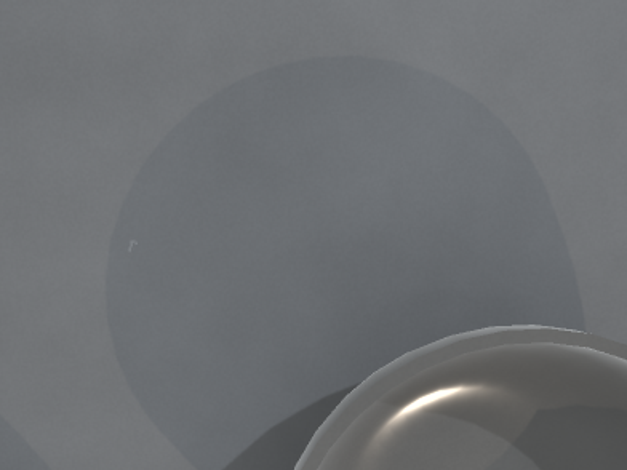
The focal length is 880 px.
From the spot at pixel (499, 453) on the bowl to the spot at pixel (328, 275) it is 6.2 centimetres.
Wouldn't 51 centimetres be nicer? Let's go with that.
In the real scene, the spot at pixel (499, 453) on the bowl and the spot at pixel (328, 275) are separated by 6.2 centimetres, point to point.
